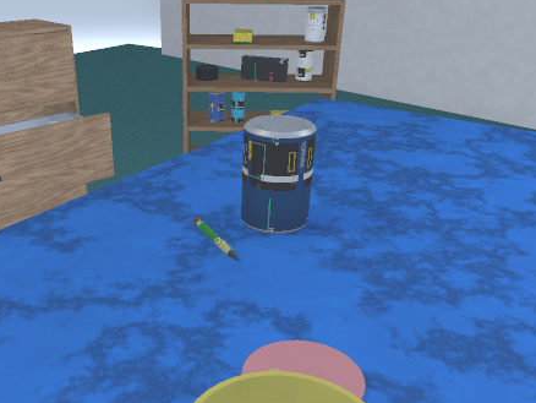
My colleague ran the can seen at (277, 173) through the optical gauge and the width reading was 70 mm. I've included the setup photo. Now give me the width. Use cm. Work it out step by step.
Physical span ≈ 7.0 cm (your figure)
No estimate is needed, so the answer is 7.0 cm.
